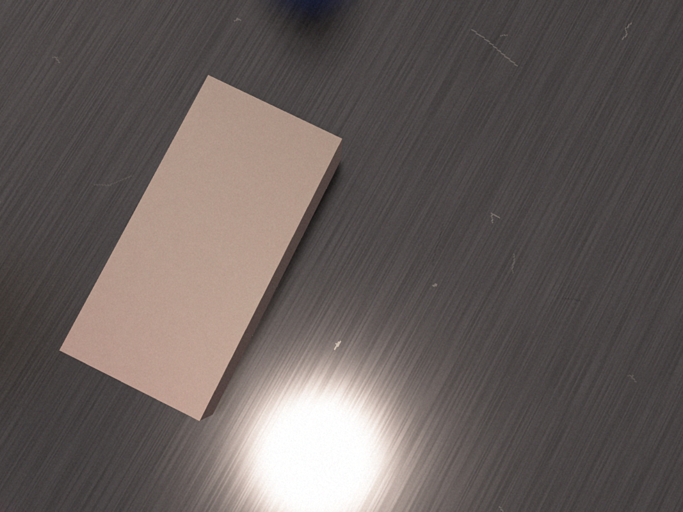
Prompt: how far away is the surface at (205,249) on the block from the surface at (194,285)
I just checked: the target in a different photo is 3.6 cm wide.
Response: roughly 1.2 cm

